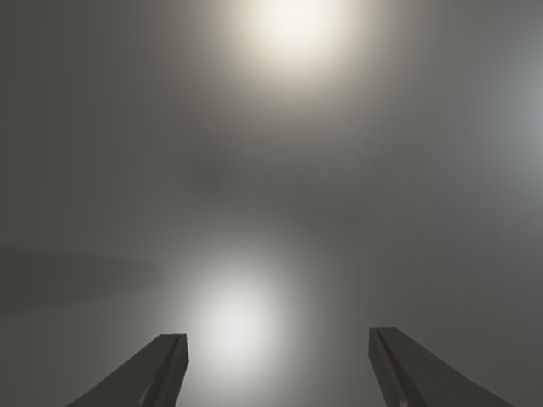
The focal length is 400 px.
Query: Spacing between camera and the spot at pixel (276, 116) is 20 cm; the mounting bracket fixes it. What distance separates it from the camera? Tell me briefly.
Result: That's 20 cm.
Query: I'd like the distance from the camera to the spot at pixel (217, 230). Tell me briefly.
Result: Depth: 21.5 cm.
